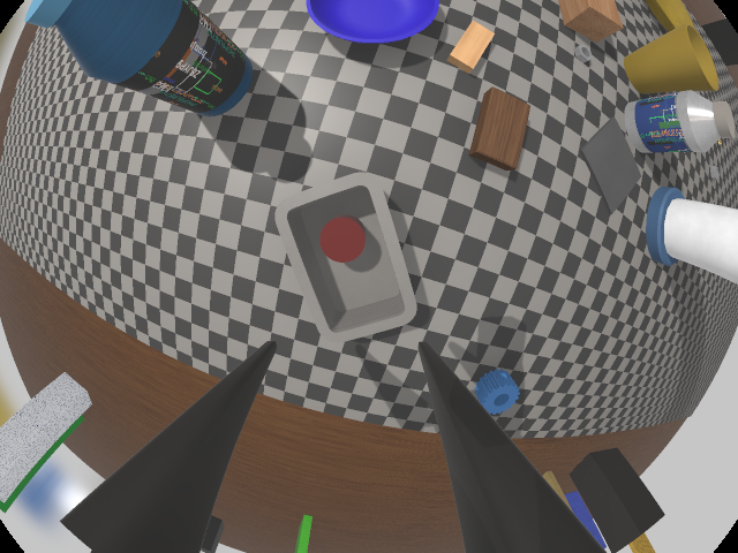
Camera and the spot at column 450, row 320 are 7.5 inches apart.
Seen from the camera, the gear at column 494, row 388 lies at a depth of 7.3 inches.
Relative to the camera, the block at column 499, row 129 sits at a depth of 5.4 inches.
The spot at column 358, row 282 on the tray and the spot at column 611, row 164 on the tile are 9 inches apart.
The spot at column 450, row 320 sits 7.5 inches from the camera.
